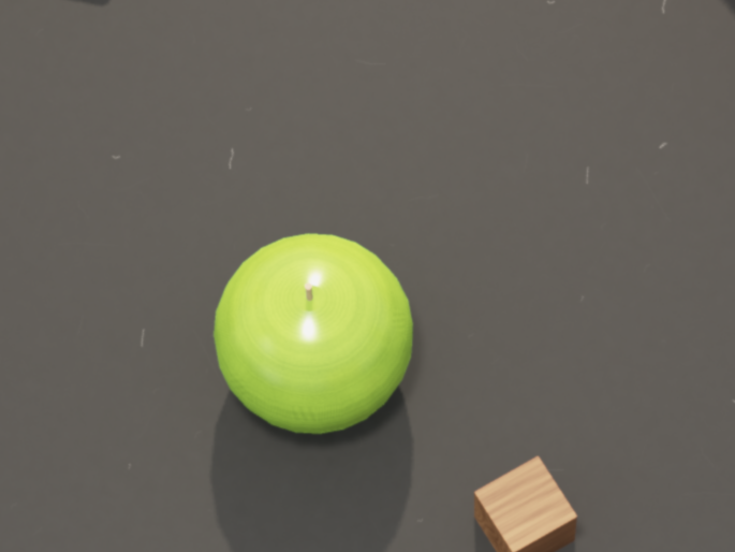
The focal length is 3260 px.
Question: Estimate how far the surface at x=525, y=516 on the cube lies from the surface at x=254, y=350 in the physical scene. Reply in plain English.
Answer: The distance is about 0.11 metres.

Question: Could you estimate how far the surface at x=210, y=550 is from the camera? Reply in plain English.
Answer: It's roughly 1.155 metres from the lens.

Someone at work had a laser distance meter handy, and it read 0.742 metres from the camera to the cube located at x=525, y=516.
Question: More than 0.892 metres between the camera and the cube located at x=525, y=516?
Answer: Nope

